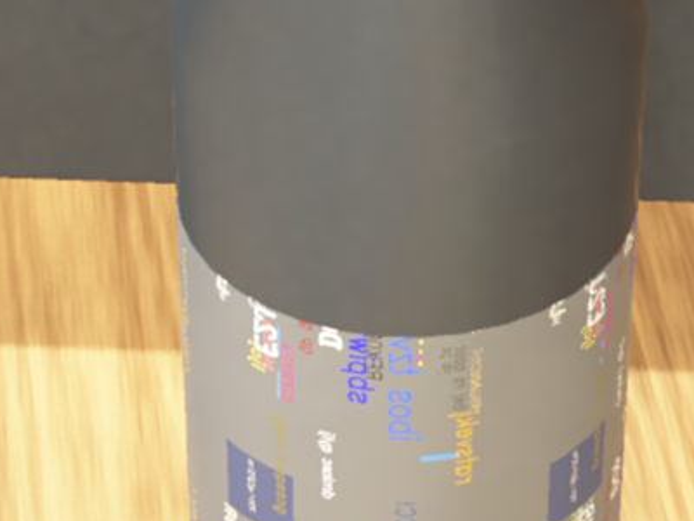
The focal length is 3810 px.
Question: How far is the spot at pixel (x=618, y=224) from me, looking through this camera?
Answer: 24 inches

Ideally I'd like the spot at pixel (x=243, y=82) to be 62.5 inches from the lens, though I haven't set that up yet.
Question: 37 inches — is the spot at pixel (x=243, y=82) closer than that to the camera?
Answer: yes

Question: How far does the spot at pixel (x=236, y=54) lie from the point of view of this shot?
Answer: 22.9 inches

